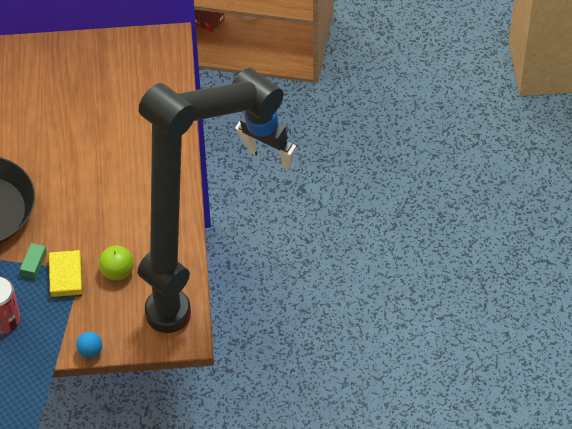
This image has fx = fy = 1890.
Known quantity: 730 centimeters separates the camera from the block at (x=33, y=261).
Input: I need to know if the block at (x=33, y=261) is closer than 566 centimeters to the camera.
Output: No
